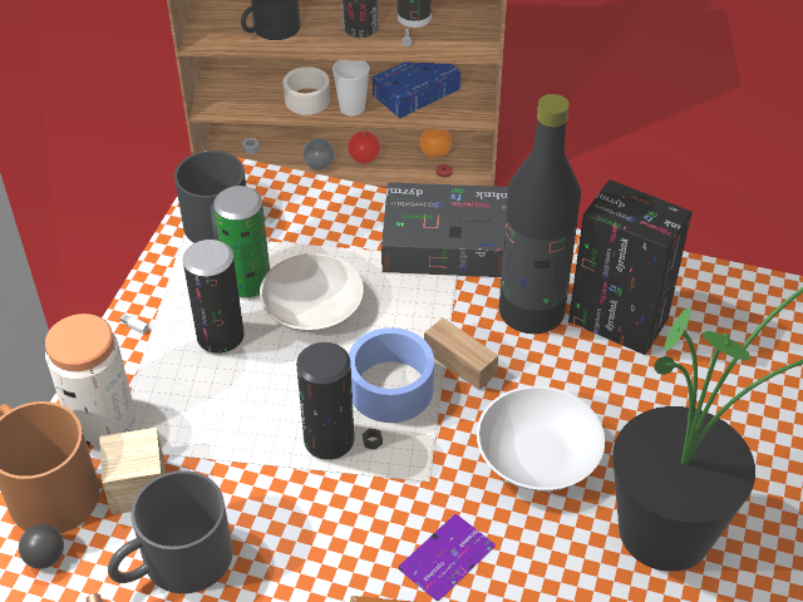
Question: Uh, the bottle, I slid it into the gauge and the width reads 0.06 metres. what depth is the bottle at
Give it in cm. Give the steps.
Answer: Physical span = 6.0 cm (from the question)
Edge pixels: (507, 210), (578, 217)
Span in pixels = √((578 − 507)² + (217 − 210)²) = 71 px
Focal length ≈ 1310 px
Distance from the camera = focal length × physical span / span in pixels = 1310 × 6.0 / 71 = 110.7 cm
